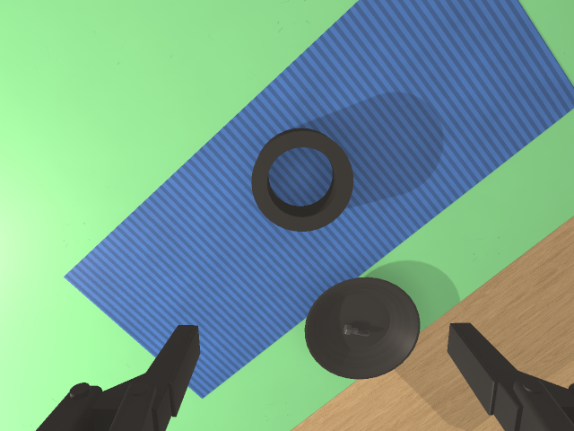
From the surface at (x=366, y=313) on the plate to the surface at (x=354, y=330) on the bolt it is 0.027 metres.
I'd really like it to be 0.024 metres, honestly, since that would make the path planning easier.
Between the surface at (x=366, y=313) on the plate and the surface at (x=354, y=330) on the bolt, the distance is 0.027 metres.
